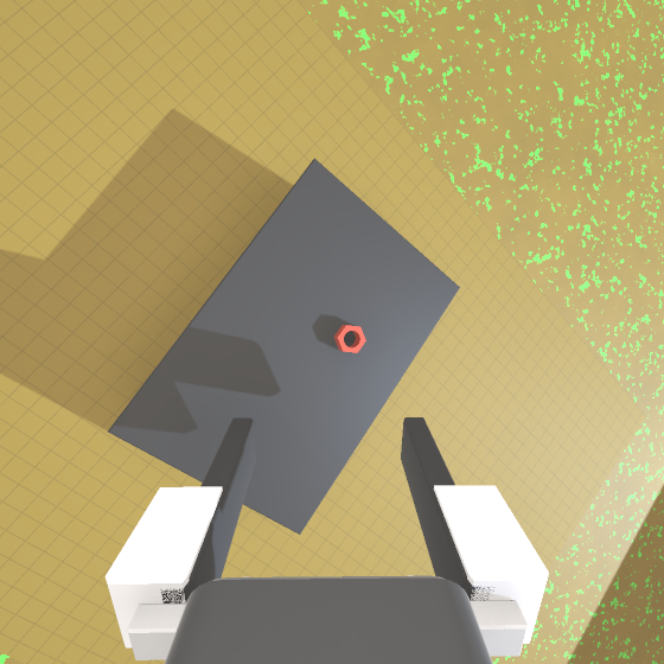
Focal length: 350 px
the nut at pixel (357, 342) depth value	17.3 cm
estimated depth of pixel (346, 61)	21.2 cm
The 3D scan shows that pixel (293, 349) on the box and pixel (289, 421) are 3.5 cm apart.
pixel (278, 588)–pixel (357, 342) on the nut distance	11.7 cm
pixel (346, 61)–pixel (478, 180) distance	11.4 cm
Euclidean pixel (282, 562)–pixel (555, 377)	23.4 cm
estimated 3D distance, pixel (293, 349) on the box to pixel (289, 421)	3.5 cm
